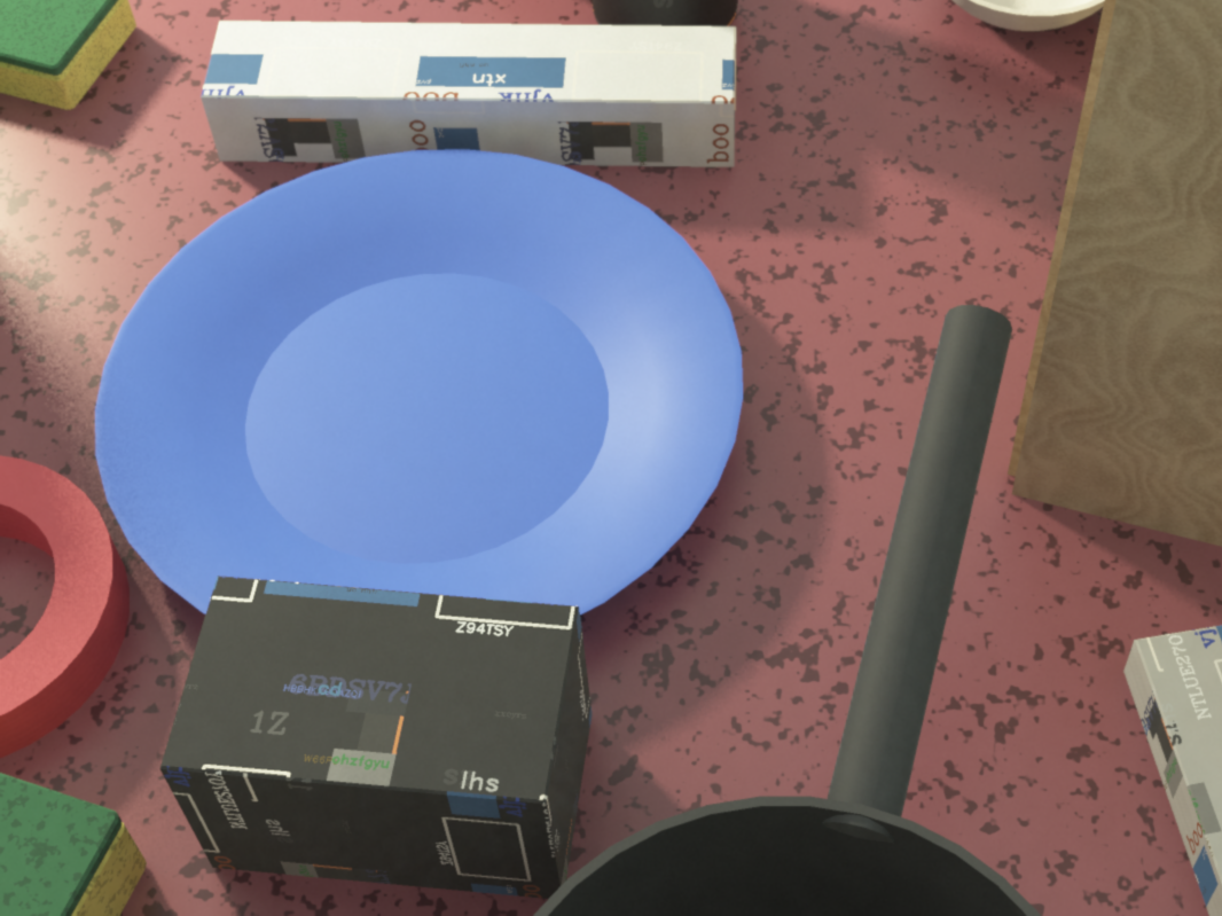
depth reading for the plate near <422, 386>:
74 cm
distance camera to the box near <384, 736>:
58 cm
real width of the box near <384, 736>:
13 cm
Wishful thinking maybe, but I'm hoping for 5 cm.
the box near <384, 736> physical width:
13 cm
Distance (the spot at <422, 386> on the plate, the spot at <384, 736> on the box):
20 cm
